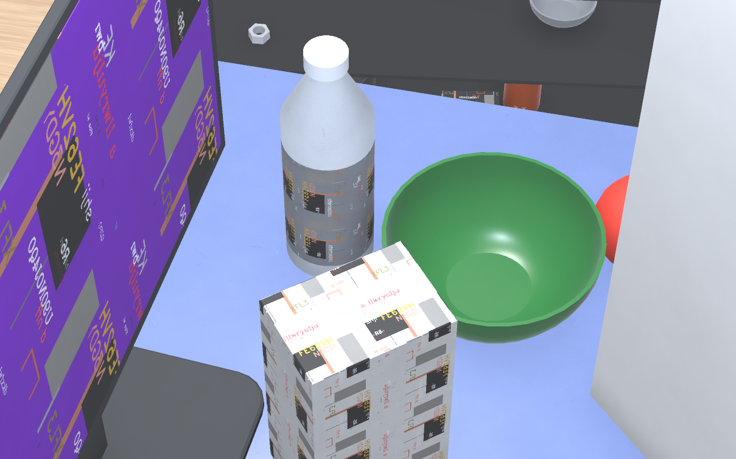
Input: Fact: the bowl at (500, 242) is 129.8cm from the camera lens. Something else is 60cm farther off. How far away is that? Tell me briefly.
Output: That would be 189.8cm.
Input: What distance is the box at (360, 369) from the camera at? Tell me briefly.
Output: Relative to the camera, the box at (360, 369) sits at a depth of 103cm.
